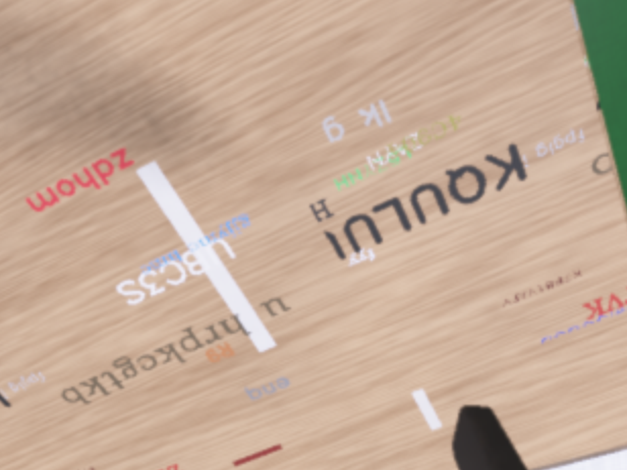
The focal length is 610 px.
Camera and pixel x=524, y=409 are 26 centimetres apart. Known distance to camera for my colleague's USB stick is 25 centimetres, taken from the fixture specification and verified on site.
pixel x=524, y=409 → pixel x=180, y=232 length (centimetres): 16
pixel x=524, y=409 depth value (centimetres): 26
